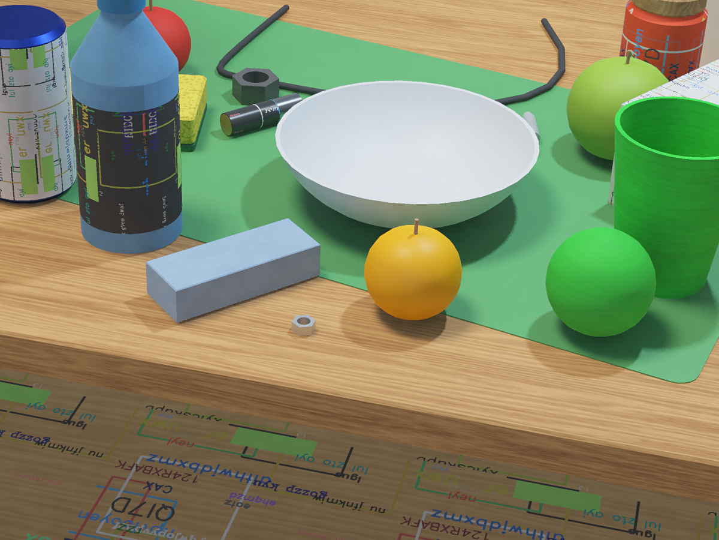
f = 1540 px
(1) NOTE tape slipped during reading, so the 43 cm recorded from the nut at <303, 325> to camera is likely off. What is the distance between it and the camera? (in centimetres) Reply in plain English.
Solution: Somewhere near 94 cm.
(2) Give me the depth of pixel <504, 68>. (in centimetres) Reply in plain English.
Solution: 128 cm, roughly.
